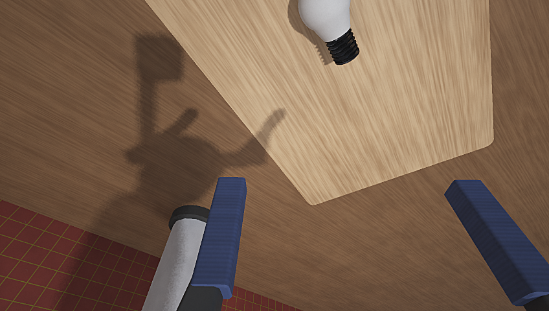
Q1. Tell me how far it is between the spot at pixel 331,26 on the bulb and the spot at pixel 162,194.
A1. Approximately 36.8 cm.

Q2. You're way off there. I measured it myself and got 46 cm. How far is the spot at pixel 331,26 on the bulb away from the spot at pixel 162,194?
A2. 46 cm.

